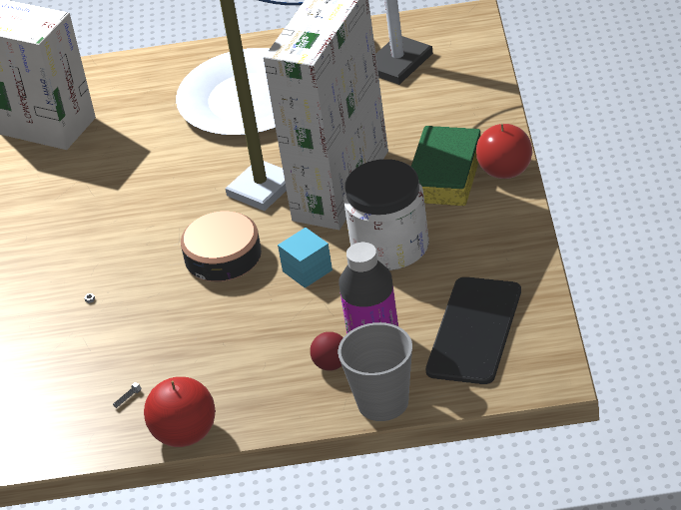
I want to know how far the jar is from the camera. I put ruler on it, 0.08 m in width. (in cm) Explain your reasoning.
Actual size ~ 8.0 cm (from the question)
Opposite edges: (346, 220), (424, 209)
Apparent size = sqrt((424 - 346)**2 + (220 - 209)**2) = 79 px
Focal length ~ 1990 px
Distance = focal length * actual size / apparent size = 1990 * 8.0 / 79 = 201.5 cm
